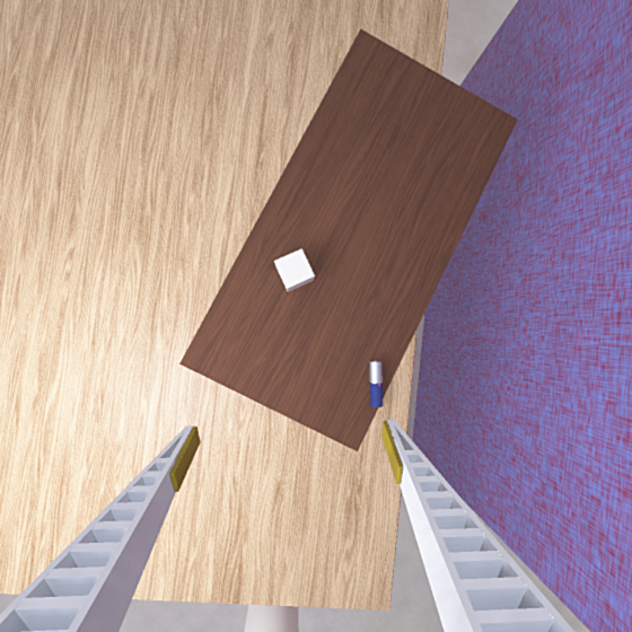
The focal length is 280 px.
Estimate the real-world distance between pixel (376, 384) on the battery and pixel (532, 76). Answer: 85.6 centimeters
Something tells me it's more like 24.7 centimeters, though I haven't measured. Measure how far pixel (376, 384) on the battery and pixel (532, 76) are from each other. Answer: 85.6 centimeters
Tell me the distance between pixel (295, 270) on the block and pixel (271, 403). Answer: 19.6 centimeters
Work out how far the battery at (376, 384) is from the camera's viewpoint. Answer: 41 centimeters
